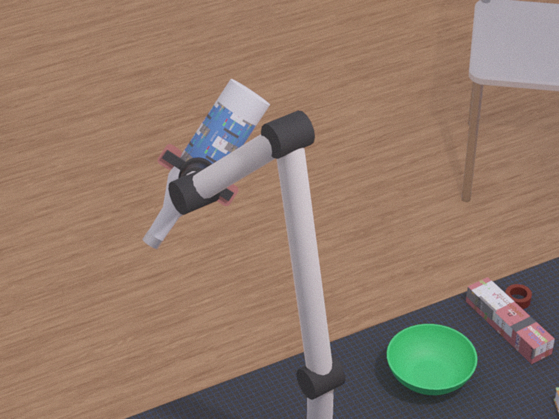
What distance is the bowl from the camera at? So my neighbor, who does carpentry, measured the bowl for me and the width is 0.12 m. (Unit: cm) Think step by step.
True span: about 12.0 cm (from the question)
Opposite edges: (387, 359), (476, 359)
Span in the image = 476 - 387 = 89 px
Focal length: about 1400 px
Distance from the camera = focal length * true span / span in the image = 1400 * 12.0 / 89 = 188.8 cm
